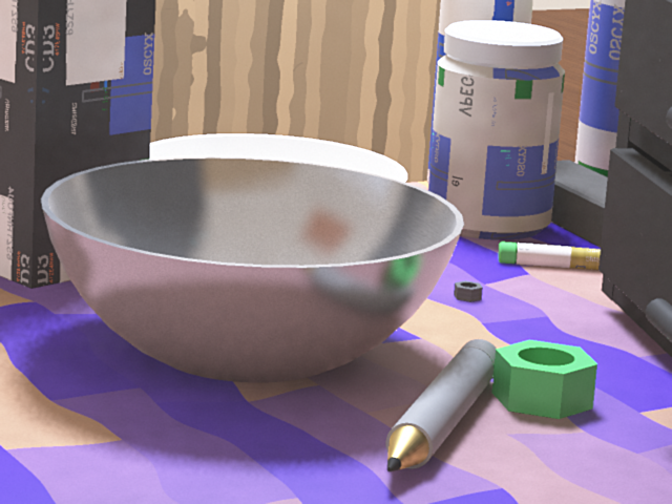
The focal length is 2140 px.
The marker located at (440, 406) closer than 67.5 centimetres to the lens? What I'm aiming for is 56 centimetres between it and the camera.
No

